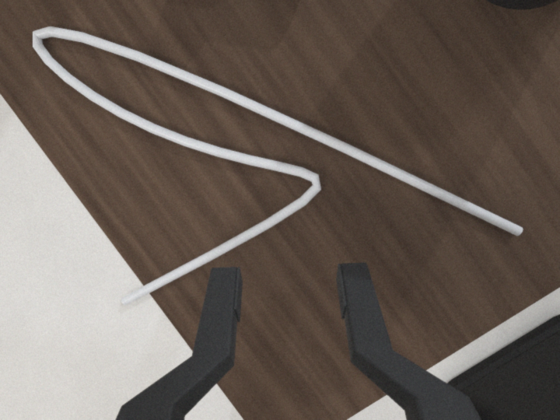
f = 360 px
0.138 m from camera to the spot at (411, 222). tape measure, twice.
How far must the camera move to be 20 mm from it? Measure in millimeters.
118 mm
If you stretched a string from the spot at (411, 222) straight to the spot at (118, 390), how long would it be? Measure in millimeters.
141 mm
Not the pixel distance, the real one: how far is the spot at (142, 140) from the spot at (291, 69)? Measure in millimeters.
64 mm
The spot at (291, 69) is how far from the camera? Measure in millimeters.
136 mm
